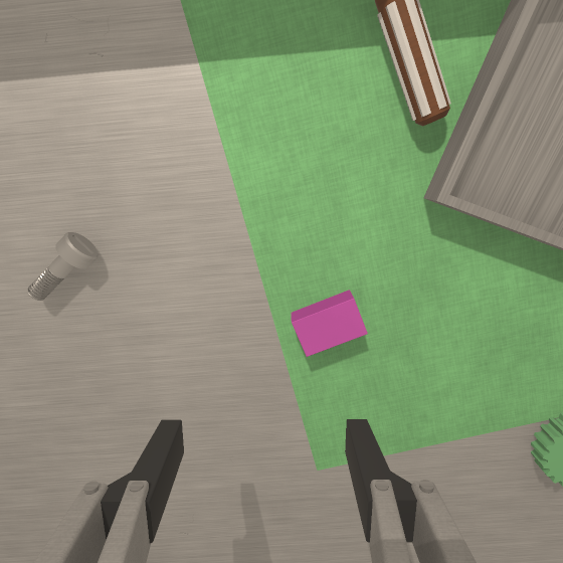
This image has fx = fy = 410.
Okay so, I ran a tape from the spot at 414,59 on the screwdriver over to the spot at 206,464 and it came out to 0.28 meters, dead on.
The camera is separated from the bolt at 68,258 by 0.227 meters.
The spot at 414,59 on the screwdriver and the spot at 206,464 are 0.28 meters apart.
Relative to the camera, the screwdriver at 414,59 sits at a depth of 0.202 meters.
